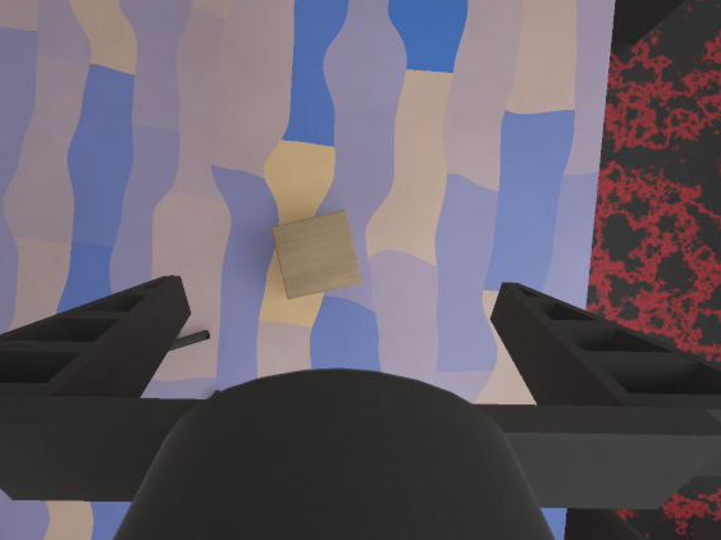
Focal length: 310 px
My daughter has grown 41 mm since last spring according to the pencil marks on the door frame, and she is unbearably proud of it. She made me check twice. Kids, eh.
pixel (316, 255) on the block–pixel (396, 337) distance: 78 mm
